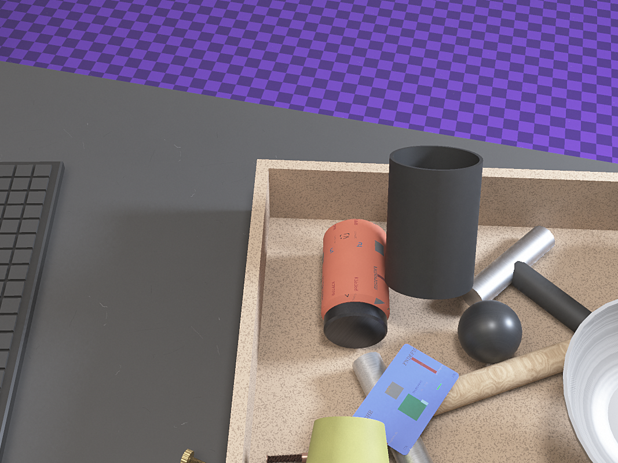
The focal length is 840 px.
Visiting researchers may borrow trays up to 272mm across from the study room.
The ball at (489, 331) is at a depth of 715mm.
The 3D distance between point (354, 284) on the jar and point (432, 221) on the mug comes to 94mm.
